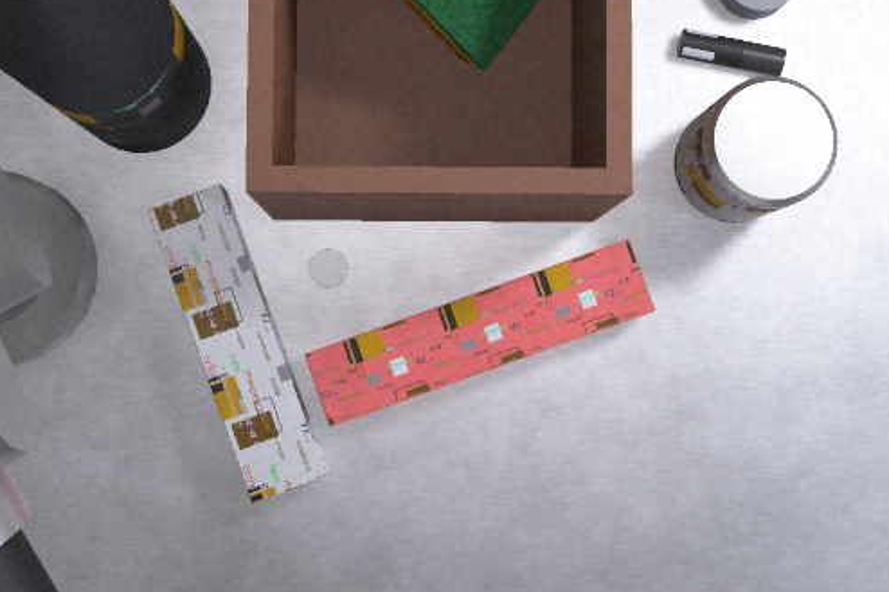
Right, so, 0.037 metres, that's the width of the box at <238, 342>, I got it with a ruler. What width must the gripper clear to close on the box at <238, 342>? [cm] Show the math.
Physical size ≈ 3.7 cm (your figure)
No estimate is needed, so the answer is 3.7 cm.
